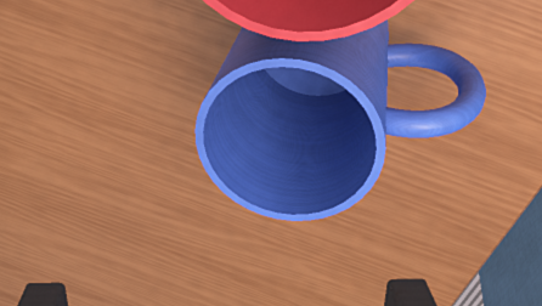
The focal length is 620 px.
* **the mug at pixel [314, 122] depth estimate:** 295mm
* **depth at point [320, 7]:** 202mm
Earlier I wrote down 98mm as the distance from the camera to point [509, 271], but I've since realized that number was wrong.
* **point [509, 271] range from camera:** 755mm
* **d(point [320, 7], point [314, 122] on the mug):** 98mm
